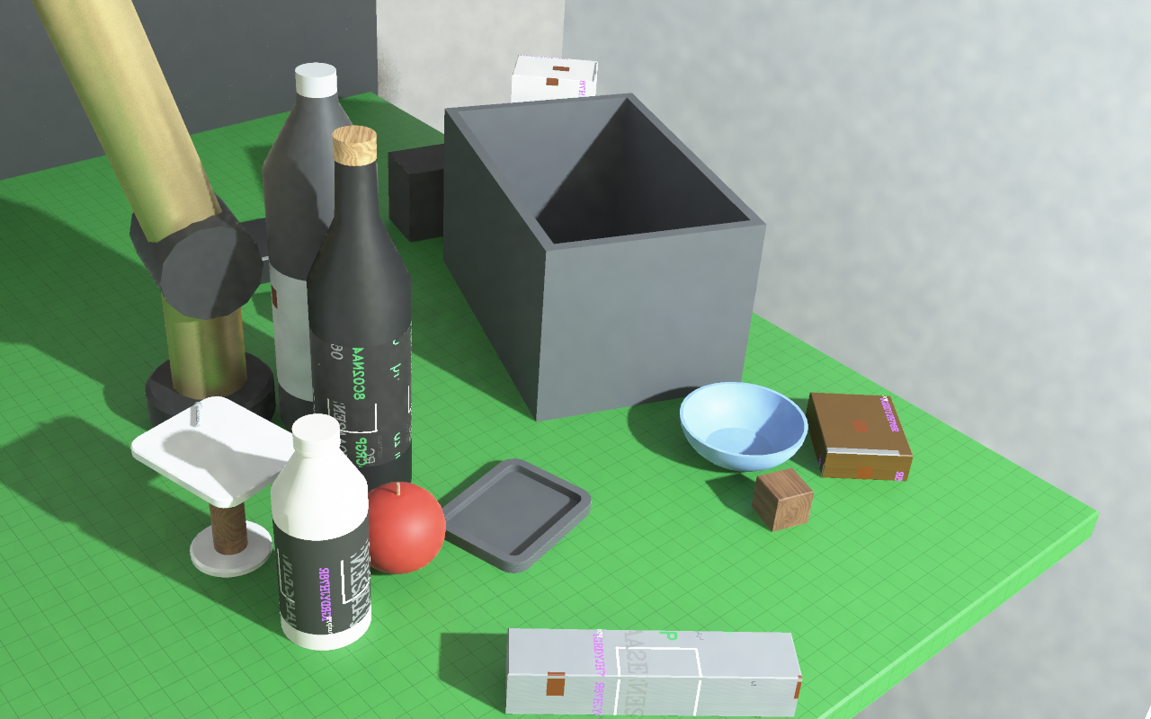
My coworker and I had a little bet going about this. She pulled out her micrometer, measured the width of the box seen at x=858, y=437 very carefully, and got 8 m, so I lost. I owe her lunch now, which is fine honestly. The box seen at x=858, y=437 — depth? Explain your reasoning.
8 m can't be right, so I'll go by the picture.
Actual size ≈ 8.0 cm
Opposite edges: (810, 434), (905, 438)
Size in pixels = √((905 - 810)² + (438 - 434)²) = 95 px
Focal length ≈ 1300 px
Depth = focal length × actual size / size in pixels = 1300 × 8.0 / 95 = 109.5 cm
